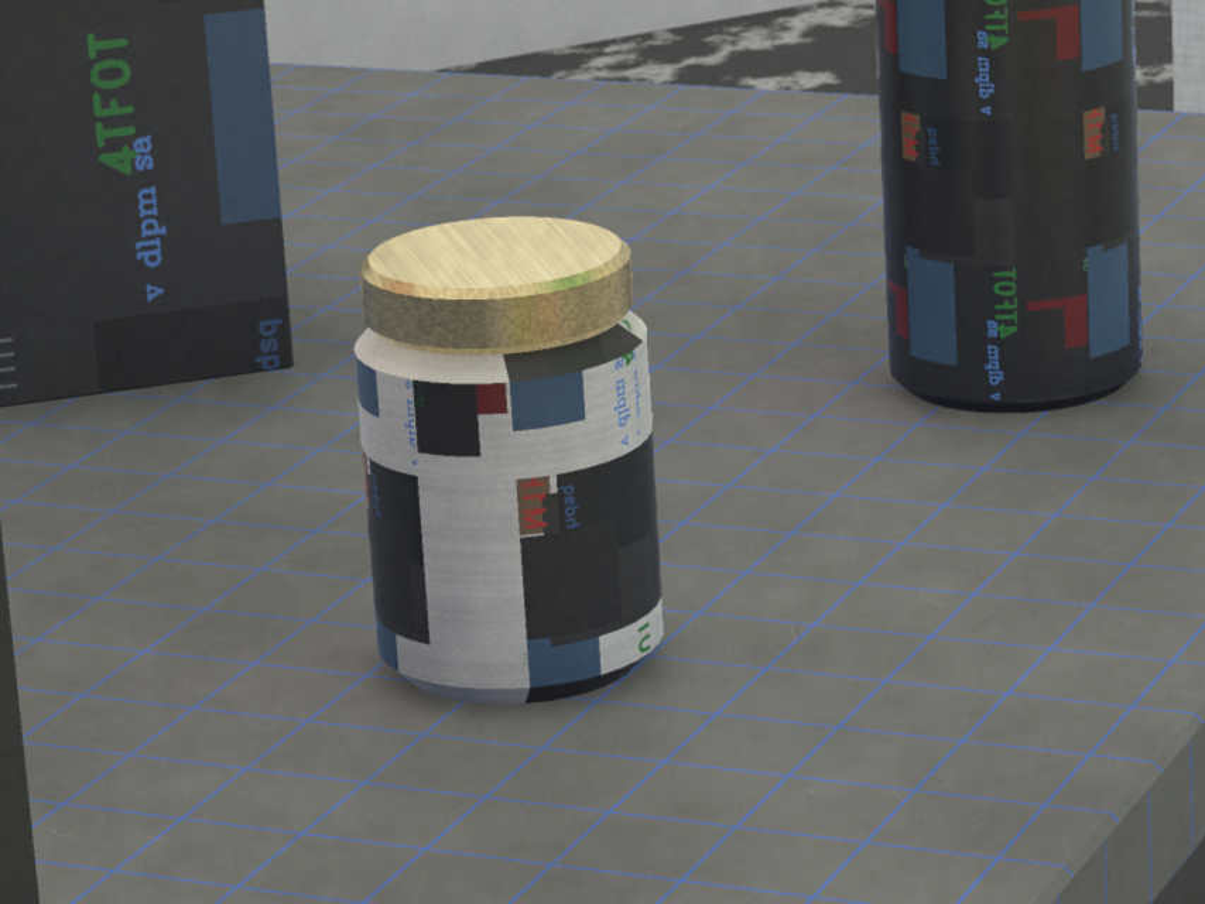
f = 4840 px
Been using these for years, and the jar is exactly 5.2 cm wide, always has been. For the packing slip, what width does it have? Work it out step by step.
True size ≈ 5.2 cm (given)
Answer: 5.2 cm
